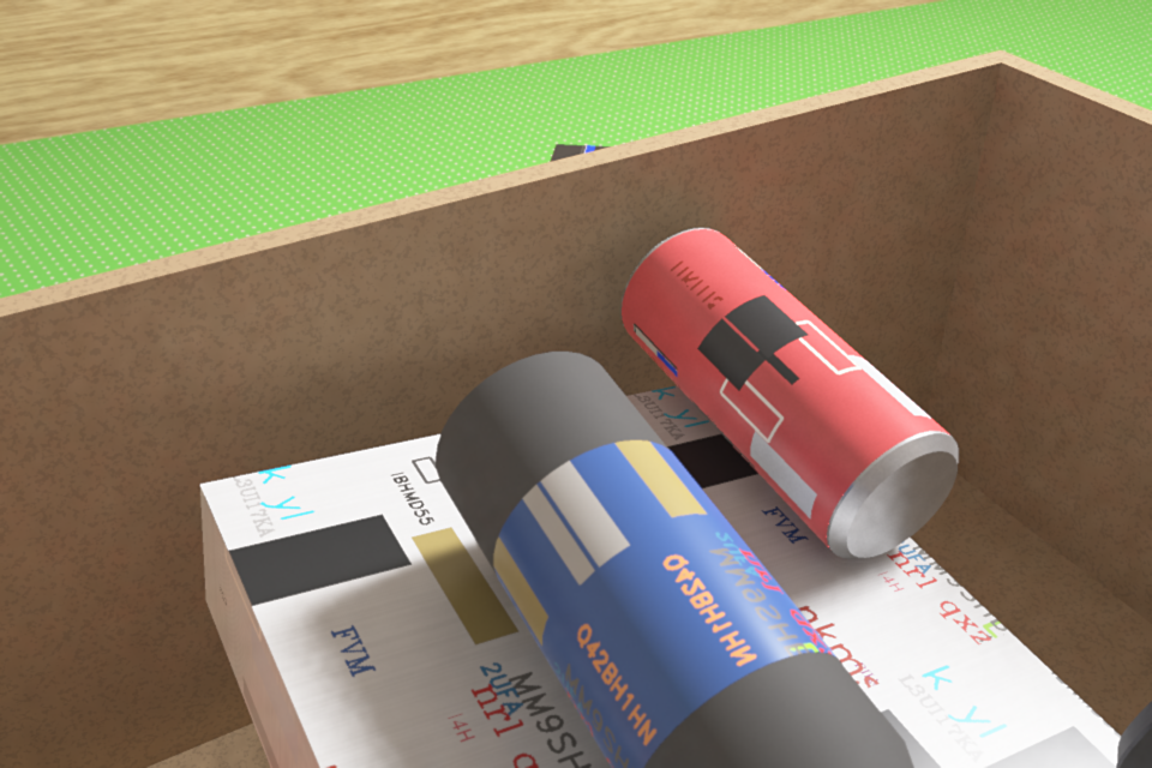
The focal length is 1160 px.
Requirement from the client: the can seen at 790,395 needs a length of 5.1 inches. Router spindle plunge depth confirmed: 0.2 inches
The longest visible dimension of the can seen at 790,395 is 5.4 inches.
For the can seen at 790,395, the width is 2 inches.
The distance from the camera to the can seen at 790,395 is 14.9 inches.
